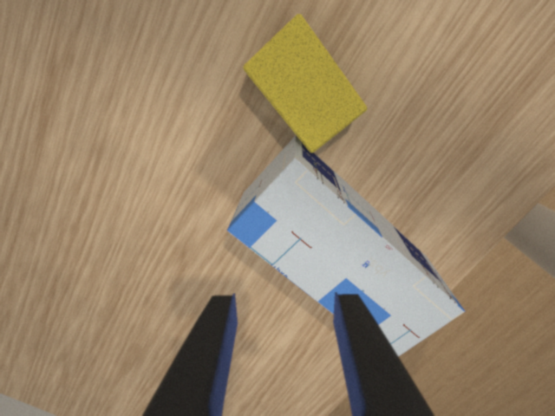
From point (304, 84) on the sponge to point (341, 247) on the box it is 5.4 inches.
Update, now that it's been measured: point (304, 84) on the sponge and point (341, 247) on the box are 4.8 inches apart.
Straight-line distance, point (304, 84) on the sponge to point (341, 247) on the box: 4.8 inches.
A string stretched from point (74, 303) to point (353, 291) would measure 12.7 inches.
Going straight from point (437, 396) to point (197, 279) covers 49.4 inches.
